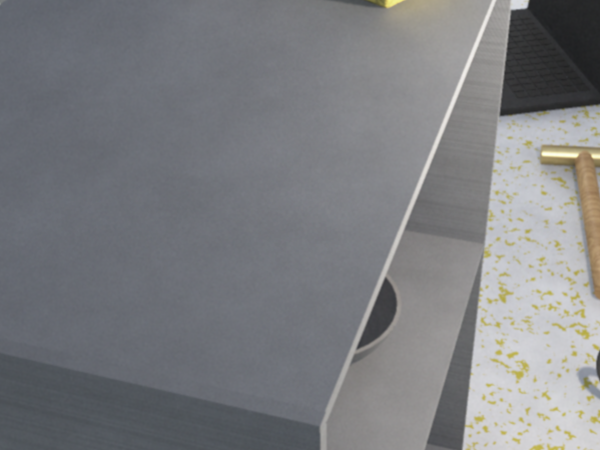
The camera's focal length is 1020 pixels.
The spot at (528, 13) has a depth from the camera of 1722 millimeters.
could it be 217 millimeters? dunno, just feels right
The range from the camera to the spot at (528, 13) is 1722 millimeters.
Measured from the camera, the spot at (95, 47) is 566 millimeters away.
